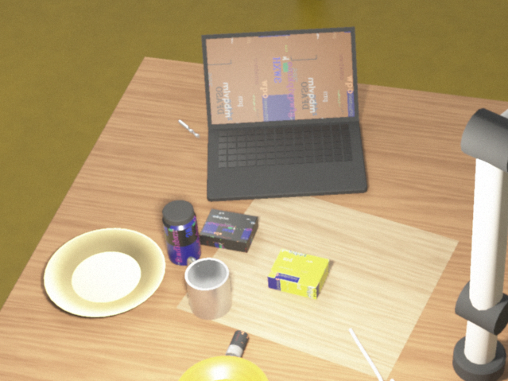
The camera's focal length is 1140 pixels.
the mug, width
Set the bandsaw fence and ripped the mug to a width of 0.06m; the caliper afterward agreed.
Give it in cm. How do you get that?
True size = 6.0 cm (as stated)
There's nothing to calculate: the width is 6.0 cm.
